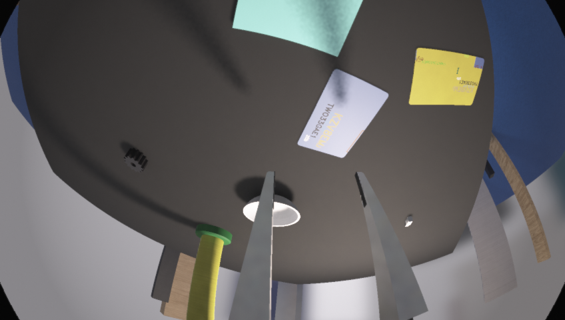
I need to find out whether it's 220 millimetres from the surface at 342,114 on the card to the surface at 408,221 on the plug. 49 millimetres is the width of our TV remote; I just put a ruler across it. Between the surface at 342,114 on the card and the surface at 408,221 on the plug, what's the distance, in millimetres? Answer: 281 millimetres
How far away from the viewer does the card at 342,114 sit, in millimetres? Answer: 160 millimetres
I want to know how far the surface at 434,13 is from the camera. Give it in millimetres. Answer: 78 millimetres
